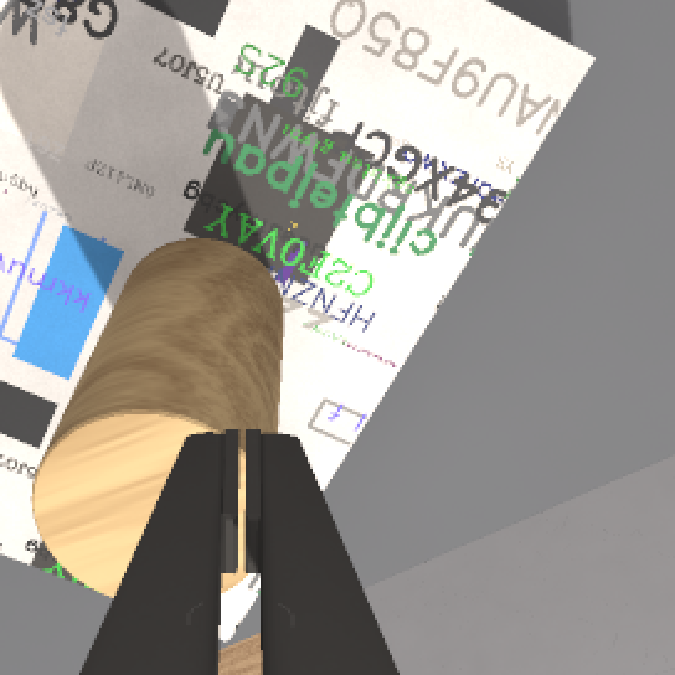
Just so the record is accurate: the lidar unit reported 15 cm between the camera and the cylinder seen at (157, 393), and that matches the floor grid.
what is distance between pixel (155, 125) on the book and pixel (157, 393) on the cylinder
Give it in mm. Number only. 84
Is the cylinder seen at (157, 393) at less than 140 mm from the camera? no
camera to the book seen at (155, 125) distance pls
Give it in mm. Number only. 207
